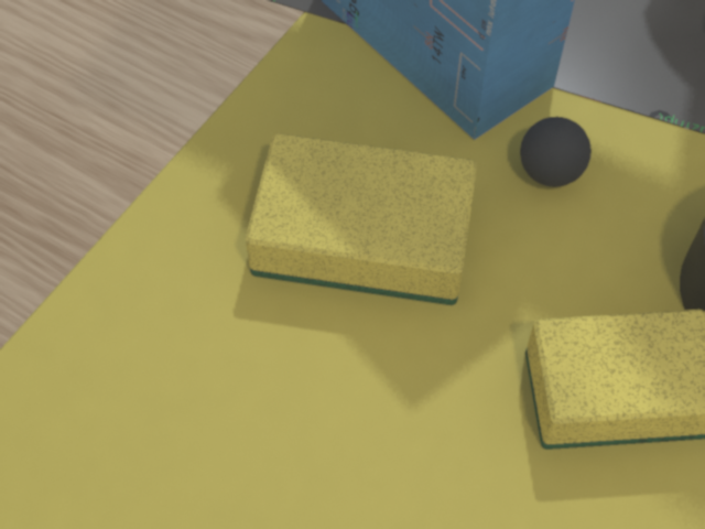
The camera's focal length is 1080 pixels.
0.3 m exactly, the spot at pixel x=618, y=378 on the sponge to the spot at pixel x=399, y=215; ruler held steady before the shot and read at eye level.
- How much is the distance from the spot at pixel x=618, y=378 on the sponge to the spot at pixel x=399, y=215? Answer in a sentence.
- Measured in 3D, the distance from the spot at pixel x=618, y=378 on the sponge to the spot at pixel x=399, y=215 is 0.3 m.
